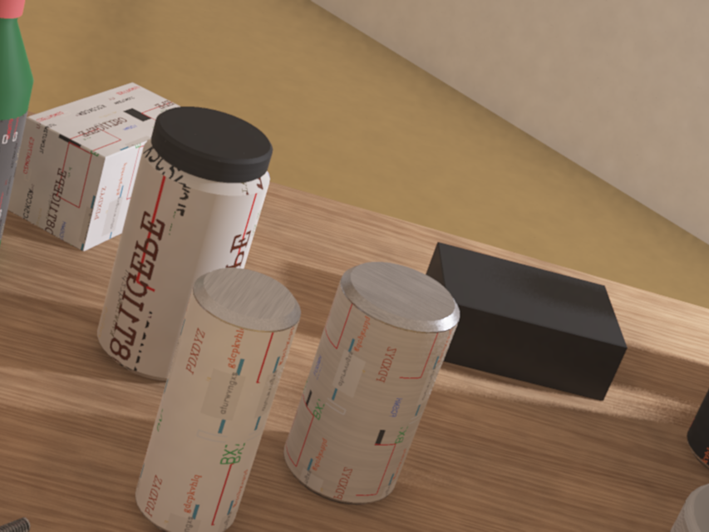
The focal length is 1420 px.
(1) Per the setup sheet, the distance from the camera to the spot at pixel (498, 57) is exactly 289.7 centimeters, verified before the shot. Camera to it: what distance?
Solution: 289.7 centimeters.
